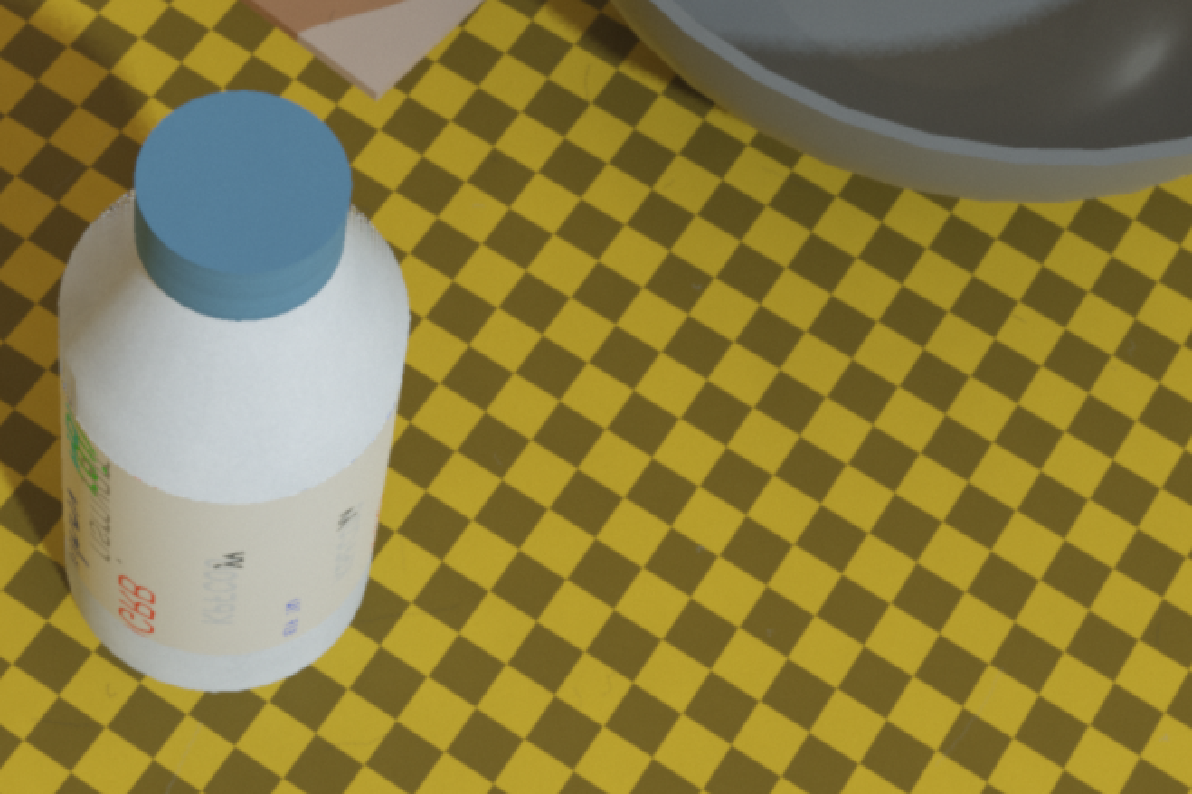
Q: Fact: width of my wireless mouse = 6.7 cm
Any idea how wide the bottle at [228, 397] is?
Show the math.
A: Depth: about 45.2 cm
Endpoints: (60, 390), (398, 390)
Size in pixels = 398 - 60 = 338 px
Focal length: about 3070 px
Actual size = depth * size in pixels / focal length = 45.2 * 338 / 3070 = 5.0 cm
